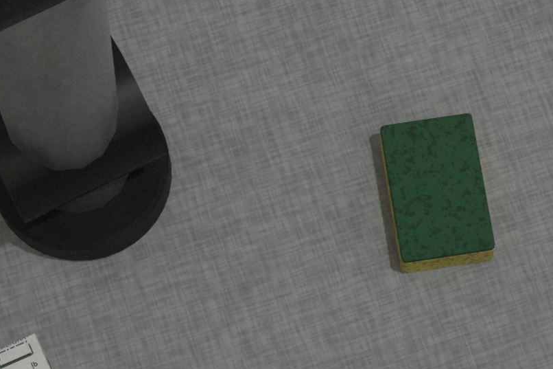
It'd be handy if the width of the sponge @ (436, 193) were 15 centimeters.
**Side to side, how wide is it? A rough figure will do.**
7 centimeters

